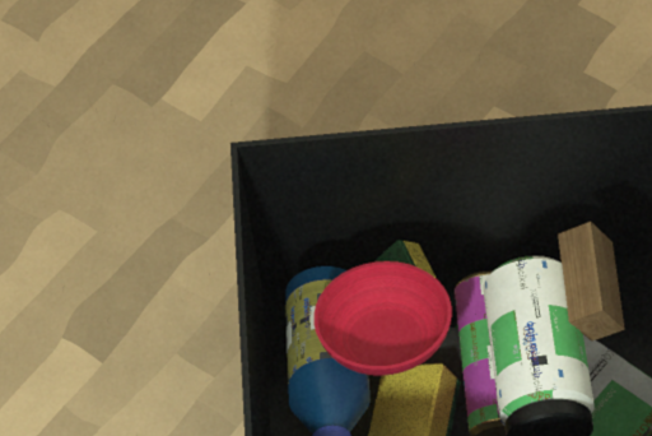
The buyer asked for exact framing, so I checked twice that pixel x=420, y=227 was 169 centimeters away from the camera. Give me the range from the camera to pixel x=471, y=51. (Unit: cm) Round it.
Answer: 189 centimeters
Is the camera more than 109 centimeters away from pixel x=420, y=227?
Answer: yes
